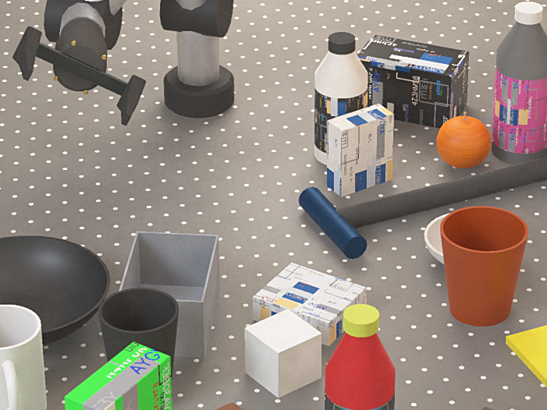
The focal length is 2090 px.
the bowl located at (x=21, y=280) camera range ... 2.12m
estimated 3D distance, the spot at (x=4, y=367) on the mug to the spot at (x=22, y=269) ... 0.26m
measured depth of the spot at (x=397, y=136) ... 2.38m
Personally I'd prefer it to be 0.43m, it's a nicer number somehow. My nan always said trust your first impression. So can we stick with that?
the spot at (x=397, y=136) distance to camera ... 2.38m
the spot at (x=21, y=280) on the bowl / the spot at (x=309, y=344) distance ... 0.33m
